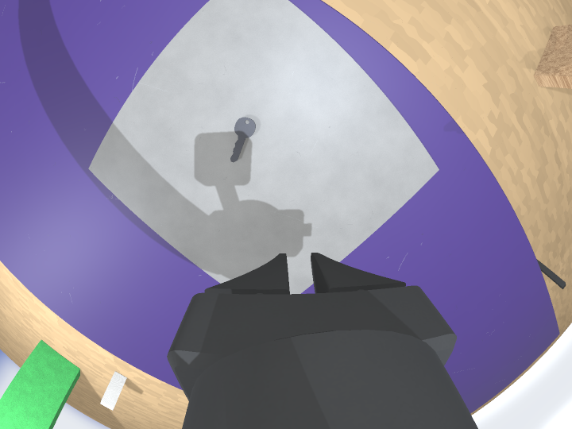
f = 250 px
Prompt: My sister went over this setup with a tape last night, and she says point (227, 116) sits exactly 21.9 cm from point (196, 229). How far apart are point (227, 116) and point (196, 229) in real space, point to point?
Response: 21.9 cm

